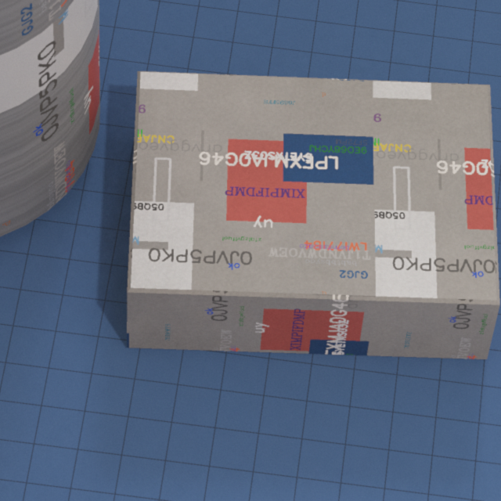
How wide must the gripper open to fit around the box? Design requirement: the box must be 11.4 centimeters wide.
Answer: 8.7 centimeters
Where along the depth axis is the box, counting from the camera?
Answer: 61.8 centimeters
